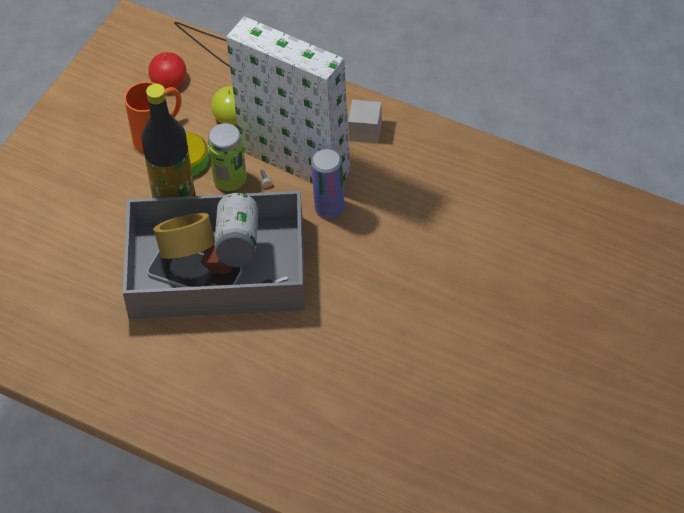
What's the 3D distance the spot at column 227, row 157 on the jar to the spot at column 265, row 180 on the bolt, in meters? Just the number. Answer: 0.1
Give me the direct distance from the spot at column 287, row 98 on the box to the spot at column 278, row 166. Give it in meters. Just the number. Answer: 0.2
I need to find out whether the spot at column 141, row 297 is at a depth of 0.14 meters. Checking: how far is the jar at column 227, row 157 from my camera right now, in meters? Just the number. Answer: 3.21
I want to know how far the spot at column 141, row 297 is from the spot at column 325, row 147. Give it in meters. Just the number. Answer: 0.41
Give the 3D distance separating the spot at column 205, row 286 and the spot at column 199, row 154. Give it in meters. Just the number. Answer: 0.33
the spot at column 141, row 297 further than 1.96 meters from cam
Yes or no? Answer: yes
